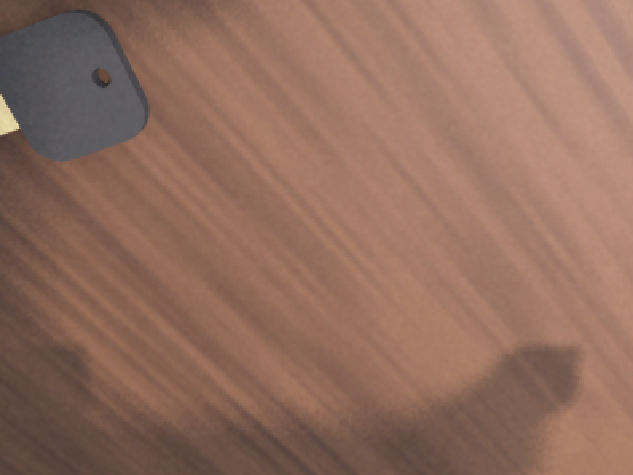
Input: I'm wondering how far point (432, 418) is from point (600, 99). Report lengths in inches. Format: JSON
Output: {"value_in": 3.7}
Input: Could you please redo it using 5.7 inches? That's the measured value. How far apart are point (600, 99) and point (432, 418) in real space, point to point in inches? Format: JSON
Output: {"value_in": 5.7}
